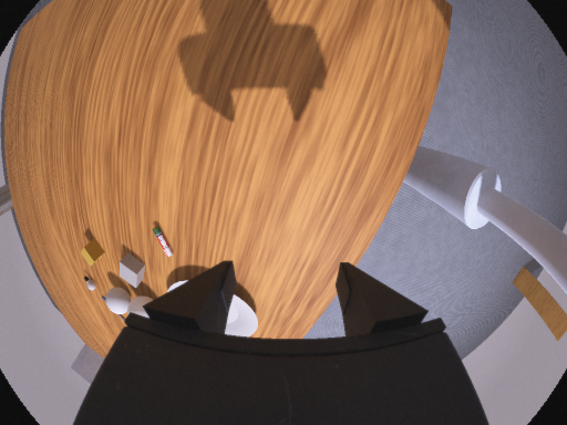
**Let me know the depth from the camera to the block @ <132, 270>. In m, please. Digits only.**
0.24

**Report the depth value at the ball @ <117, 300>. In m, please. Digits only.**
0.263

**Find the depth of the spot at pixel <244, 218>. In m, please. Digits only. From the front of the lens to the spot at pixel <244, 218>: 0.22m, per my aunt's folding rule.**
0.22

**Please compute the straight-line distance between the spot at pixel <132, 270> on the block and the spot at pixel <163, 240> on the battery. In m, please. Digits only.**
0.09

